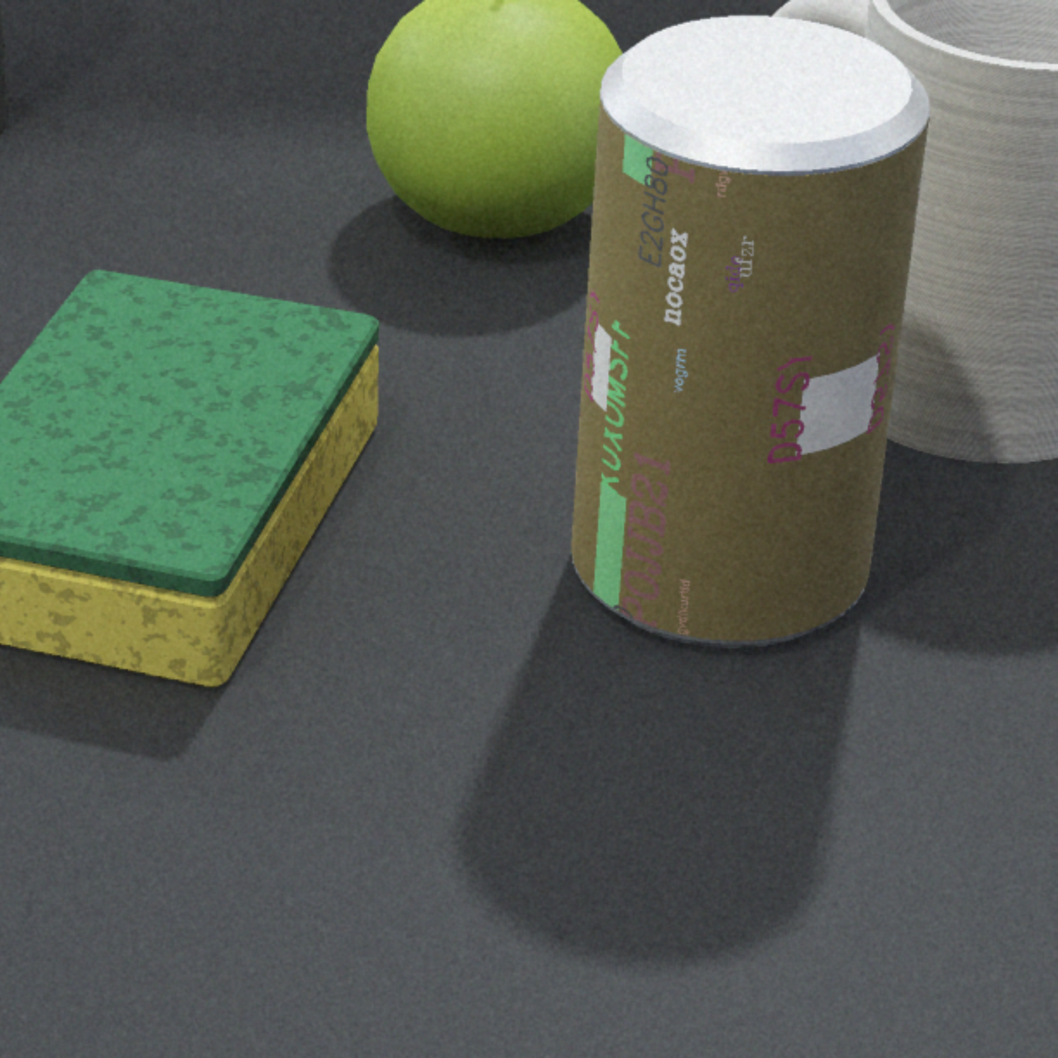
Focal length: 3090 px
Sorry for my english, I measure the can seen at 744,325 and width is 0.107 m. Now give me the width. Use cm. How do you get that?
Actual size = 10.7 cm (from the question)
So the width is 10.7 cm.
